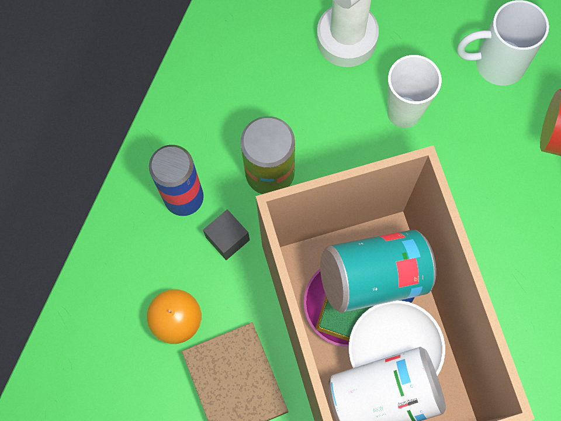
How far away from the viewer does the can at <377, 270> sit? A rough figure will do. 36 inches.
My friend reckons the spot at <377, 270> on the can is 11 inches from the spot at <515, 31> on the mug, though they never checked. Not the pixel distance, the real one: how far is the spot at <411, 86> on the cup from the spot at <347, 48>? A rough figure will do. 4 inches.
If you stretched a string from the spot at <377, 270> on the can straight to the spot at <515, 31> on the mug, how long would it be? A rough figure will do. 18 inches.
